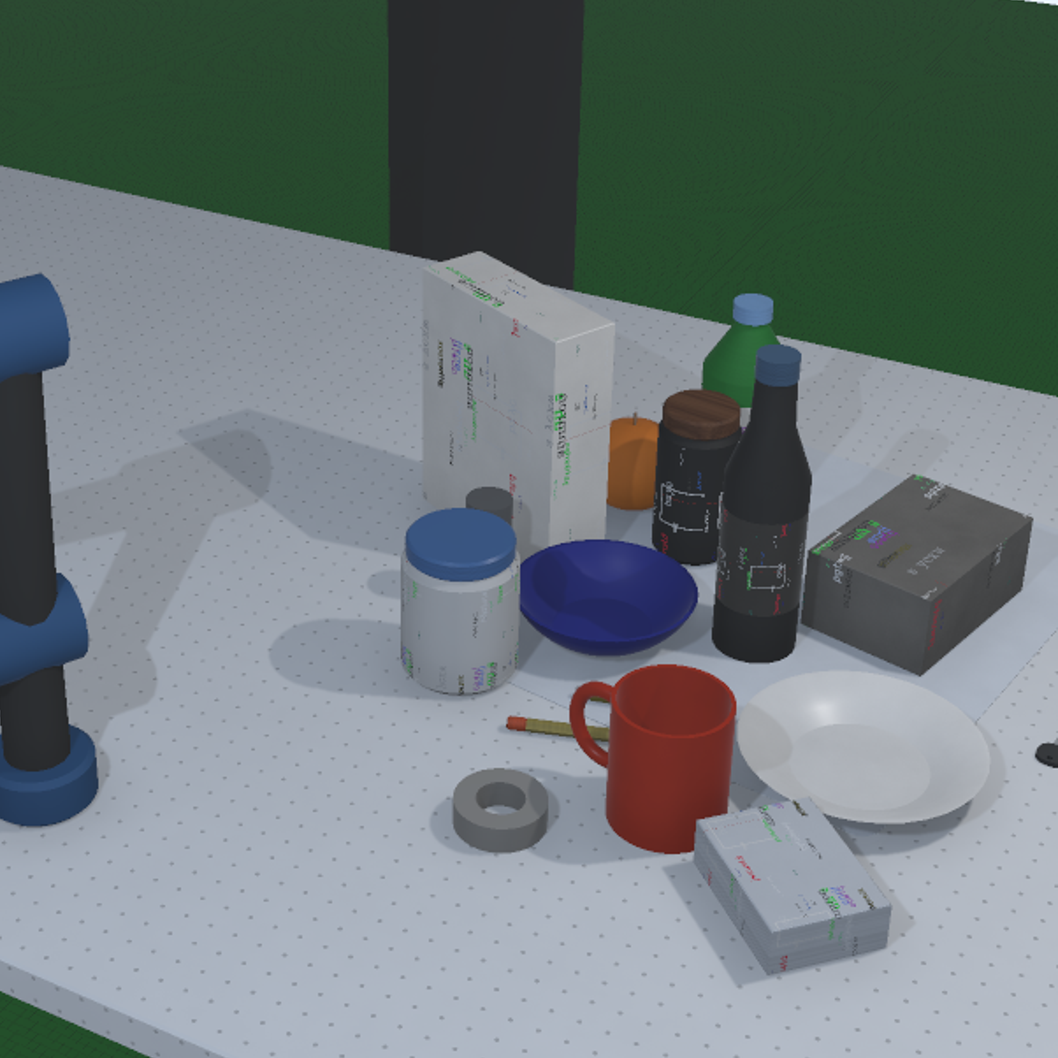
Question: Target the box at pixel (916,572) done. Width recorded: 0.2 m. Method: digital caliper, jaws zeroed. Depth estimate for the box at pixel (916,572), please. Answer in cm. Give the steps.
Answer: Actual size ≈ 20.0 cm, as given
Edge pixels: (832, 533), (1000, 608)
Size in the image = √((1000 - 832)² + (608 - 533)²) = 184 px
Focal length ≈ 2060 px
Distance = focal length · actual size / size in the image = 2060 · 20.0 / 184 = 223.9 cm
